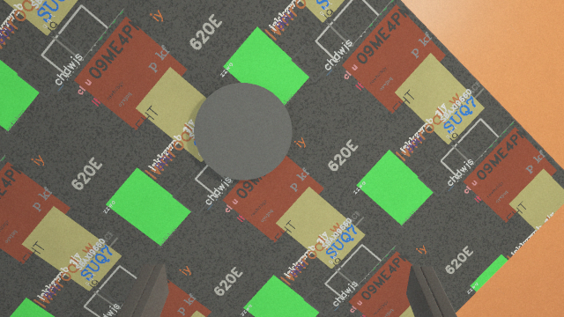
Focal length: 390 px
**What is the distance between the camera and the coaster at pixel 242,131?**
35.2 cm

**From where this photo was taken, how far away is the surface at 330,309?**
39.7 cm

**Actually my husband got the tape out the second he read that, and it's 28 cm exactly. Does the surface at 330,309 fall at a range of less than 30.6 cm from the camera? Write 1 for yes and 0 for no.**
1

